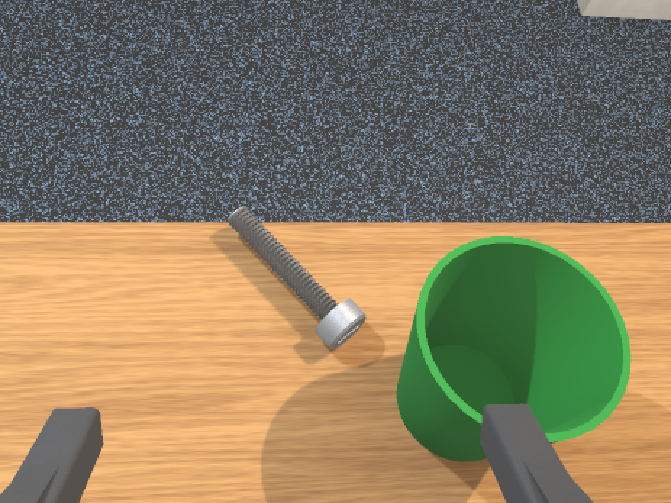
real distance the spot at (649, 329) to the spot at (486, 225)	9.7 centimeters
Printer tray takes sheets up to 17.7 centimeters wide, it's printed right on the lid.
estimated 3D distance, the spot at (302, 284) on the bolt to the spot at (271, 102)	101.9 centimeters
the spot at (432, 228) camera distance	39.5 centimeters
